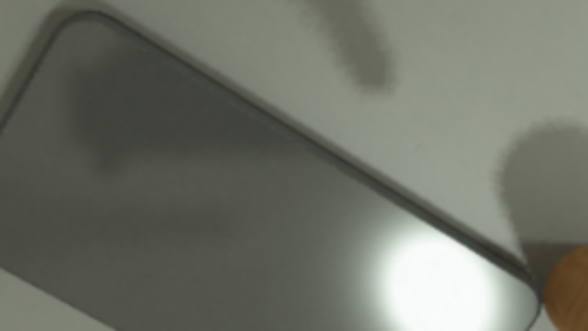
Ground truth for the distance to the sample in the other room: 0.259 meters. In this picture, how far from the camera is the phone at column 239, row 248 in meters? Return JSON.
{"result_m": 0.219}
